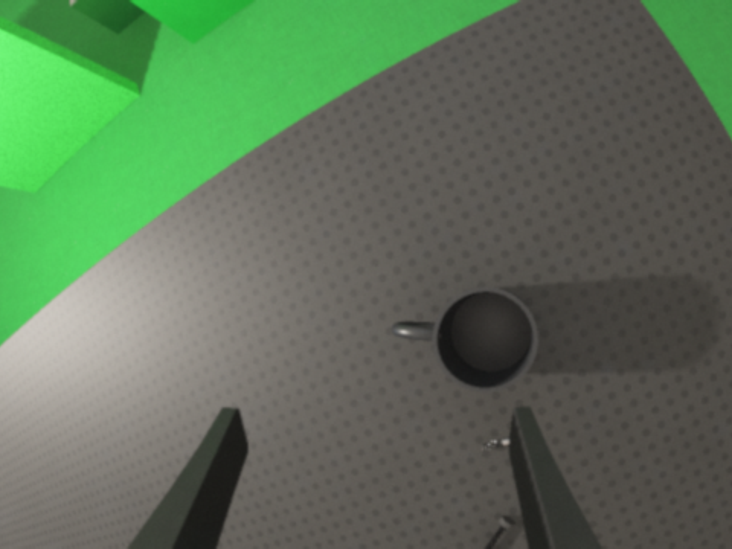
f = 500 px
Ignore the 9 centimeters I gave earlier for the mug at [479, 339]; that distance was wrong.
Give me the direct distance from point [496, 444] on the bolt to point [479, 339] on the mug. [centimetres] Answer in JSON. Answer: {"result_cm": 8.8}
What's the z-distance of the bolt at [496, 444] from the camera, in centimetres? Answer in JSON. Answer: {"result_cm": 38.4}
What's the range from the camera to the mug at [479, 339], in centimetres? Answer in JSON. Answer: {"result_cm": 39.5}
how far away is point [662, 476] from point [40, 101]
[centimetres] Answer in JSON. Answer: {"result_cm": 176.4}
